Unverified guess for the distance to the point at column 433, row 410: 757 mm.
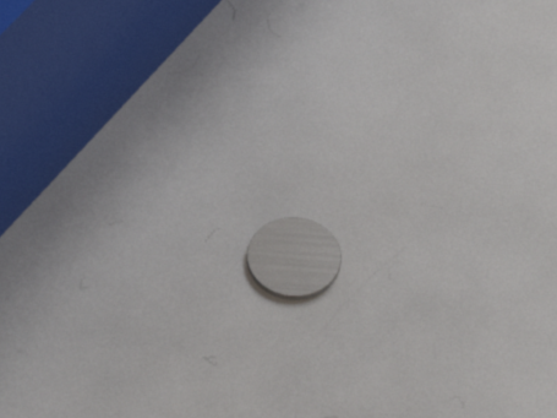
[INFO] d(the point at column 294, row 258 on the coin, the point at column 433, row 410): 53 mm
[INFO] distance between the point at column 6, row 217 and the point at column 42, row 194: 14 mm
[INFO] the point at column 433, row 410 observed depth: 651 mm
